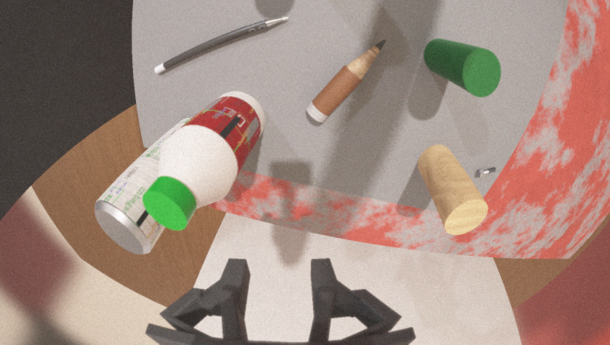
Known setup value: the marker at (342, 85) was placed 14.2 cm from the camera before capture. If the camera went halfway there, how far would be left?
Going by the figure you gave, it's 7.1 cm.
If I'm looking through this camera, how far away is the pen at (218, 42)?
That's 13.8 cm.
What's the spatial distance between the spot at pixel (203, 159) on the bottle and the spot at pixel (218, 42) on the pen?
It comes to 9.5 cm.
